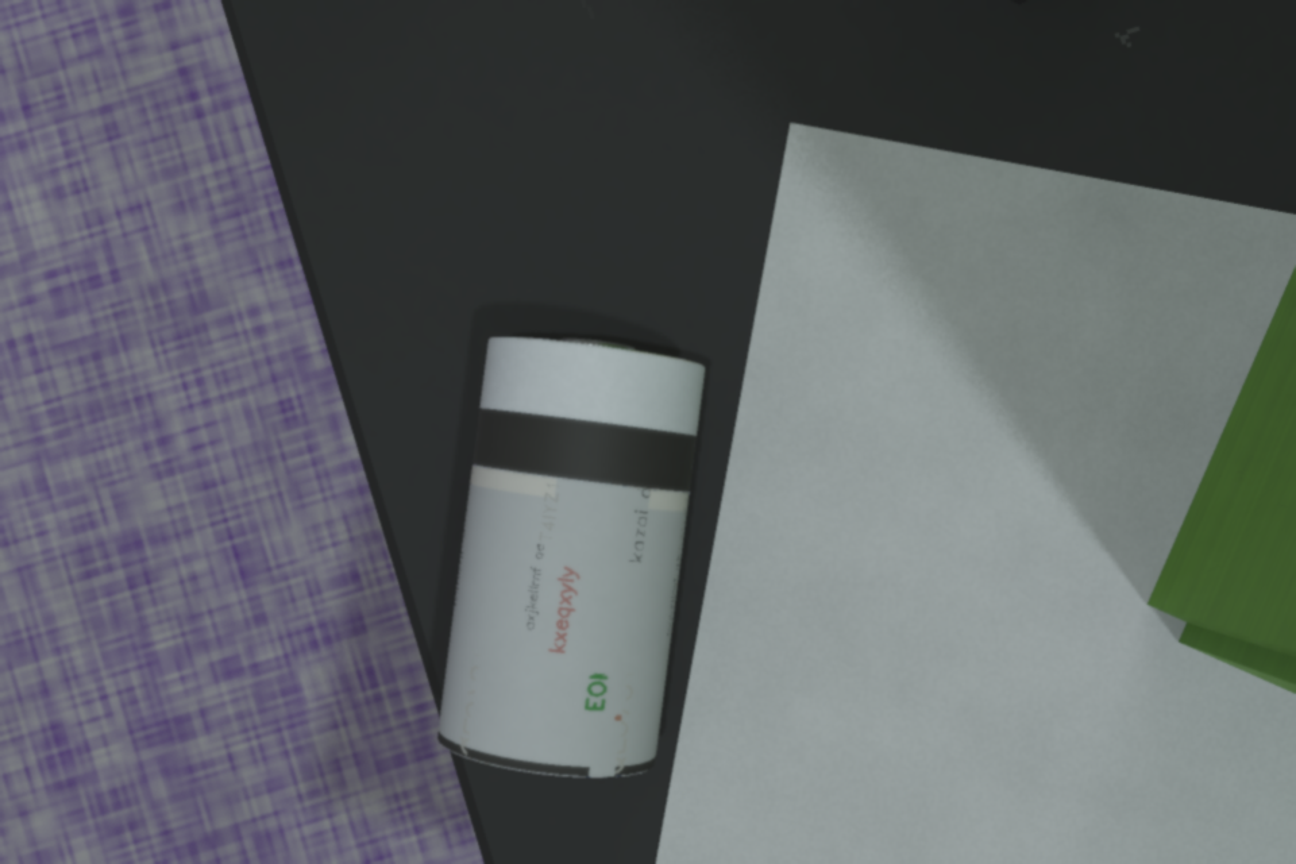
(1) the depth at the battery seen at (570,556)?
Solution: 20.9 cm, roughly.
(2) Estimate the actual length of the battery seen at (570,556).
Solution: 6.1 cm end to end.
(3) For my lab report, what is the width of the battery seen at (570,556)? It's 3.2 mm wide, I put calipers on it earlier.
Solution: It looks closer to 3.2 cm, so I'd double-check that 3.2 mm.
